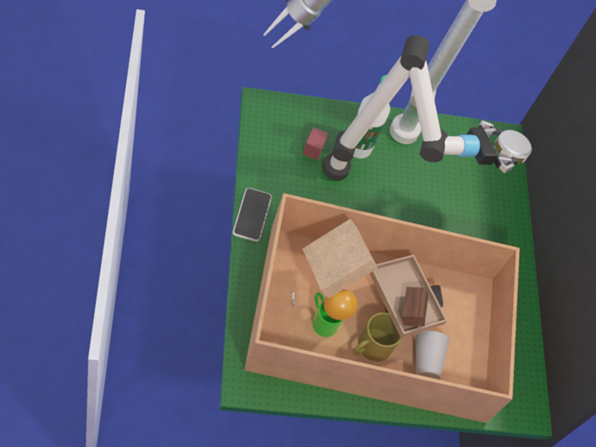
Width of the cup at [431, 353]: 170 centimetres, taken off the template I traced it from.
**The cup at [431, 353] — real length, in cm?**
around 11 centimetres

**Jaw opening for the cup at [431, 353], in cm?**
I think there's been a mix-up: it looks like 7 centimetres, not 170 centimetres.

